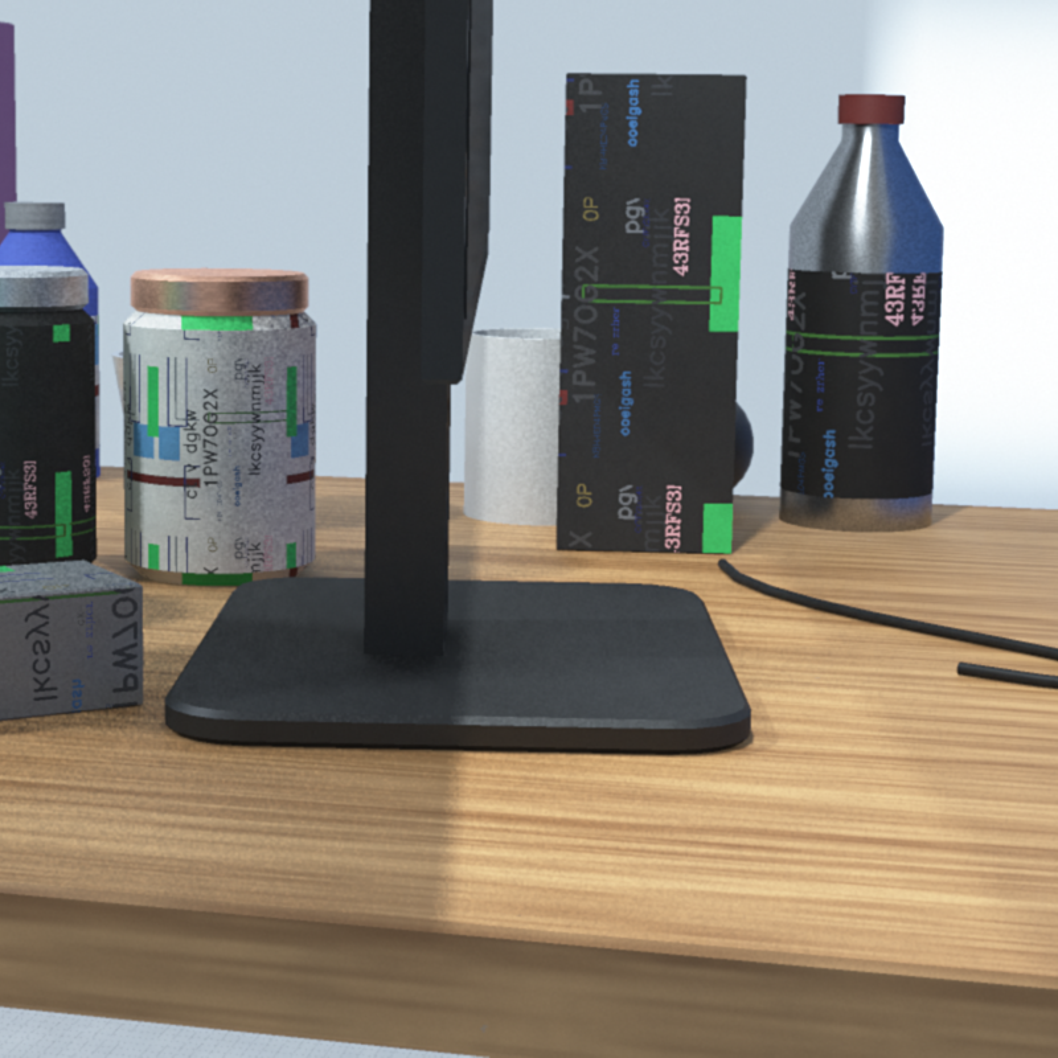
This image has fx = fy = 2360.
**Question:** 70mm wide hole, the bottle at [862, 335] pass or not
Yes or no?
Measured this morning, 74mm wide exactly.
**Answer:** No

